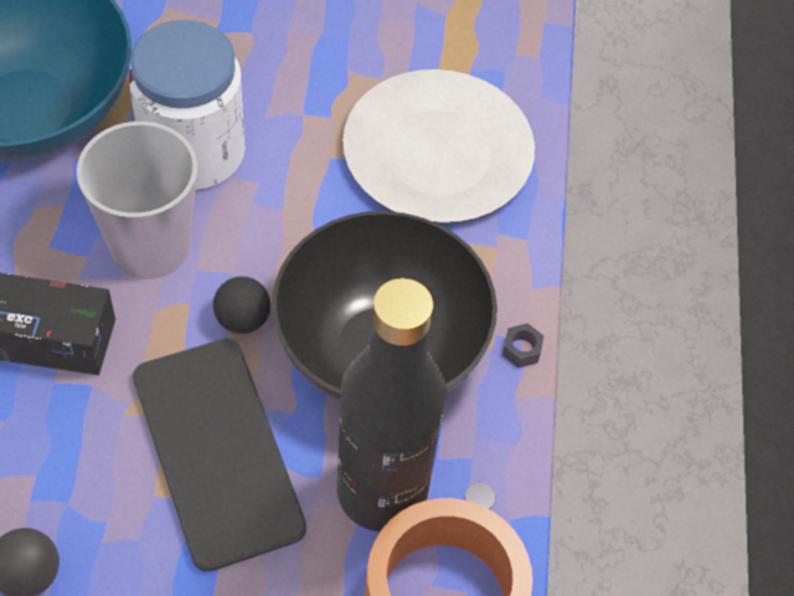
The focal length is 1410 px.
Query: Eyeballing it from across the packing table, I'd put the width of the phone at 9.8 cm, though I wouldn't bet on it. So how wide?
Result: 7.5 cm
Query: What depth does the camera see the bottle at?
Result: 77.5 cm
